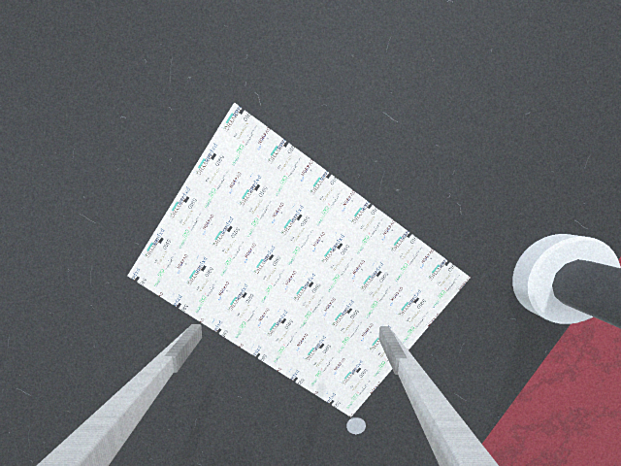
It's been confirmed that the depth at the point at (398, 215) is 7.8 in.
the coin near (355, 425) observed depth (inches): 9
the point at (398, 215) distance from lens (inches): 7.8
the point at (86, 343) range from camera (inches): 8.5
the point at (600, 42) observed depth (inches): 7
